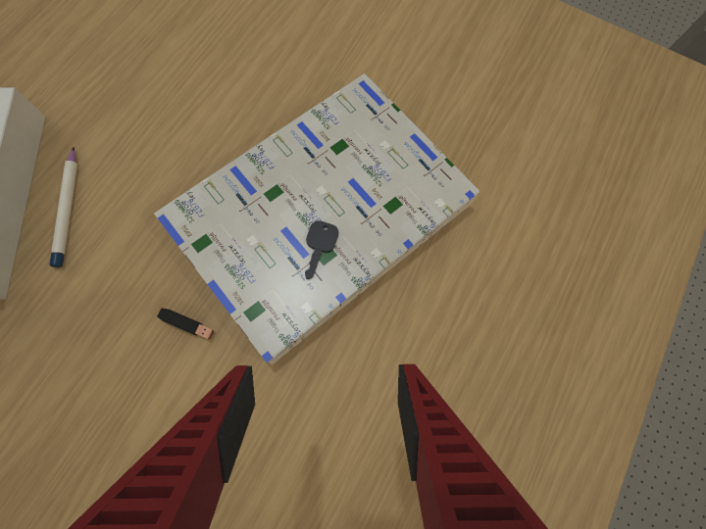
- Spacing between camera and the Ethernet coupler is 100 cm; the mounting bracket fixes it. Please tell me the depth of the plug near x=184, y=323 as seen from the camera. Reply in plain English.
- Approximately 34 cm.
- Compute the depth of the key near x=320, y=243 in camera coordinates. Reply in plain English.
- The camera is 34.1 cm from the key near x=320, y=243.
